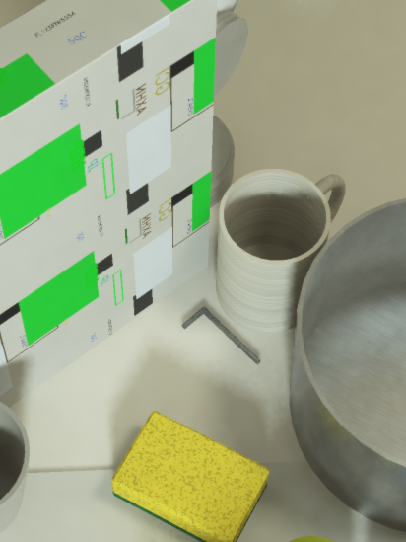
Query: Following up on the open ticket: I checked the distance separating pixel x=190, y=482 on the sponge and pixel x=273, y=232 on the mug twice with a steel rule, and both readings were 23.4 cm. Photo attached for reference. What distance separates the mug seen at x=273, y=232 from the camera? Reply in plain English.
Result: The distance from the camera to the mug seen at x=273, y=232 is 113.9 cm.
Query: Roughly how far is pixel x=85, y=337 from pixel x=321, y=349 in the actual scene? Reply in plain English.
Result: The distance from pixel x=85, y=337 to pixel x=321, y=349 is 19.2 cm.
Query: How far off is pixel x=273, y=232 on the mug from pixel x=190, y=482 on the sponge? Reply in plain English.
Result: Measured point to point, pixel x=190, y=482 on the sponge and pixel x=273, y=232 on the mug are 23.4 cm apart.
